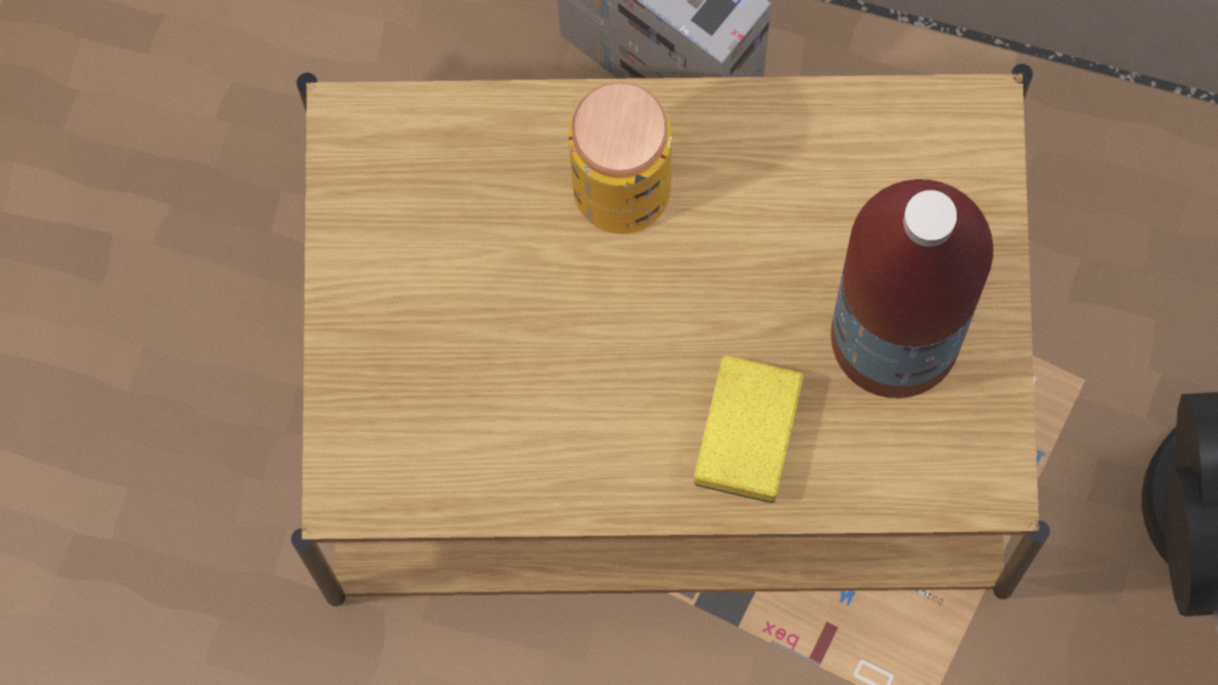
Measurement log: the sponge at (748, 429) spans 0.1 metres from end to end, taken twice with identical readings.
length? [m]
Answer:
0.1 metres
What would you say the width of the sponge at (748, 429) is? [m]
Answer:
0.06 metres
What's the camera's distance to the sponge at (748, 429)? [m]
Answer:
2.6 metres
